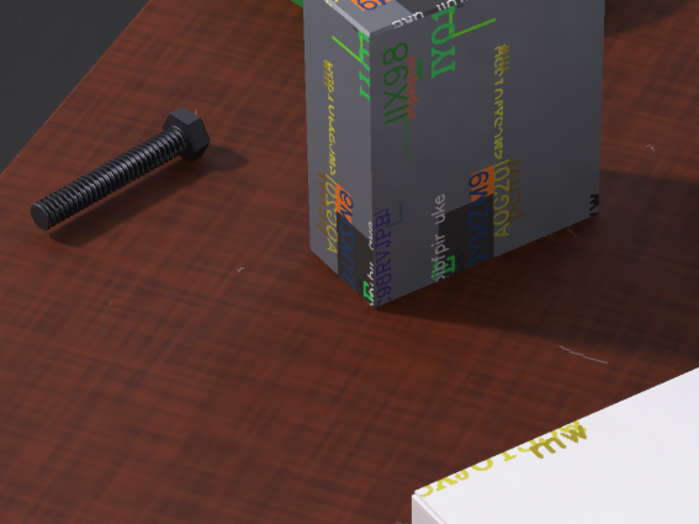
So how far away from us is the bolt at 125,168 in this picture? The depth at the bolt at 125,168 is 95.9cm.
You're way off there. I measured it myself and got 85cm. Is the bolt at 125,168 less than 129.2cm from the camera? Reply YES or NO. YES
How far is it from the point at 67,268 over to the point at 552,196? The segment joining the point at 67,268 and the point at 552,196 has a length of 11.1cm.
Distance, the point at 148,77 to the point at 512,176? The 3D distance between the point at 148,77 and the point at 512,176 comes to 11.4cm.
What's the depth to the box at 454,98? Along the camera's viewing axis, the box at 454,98 is 79.8cm out.
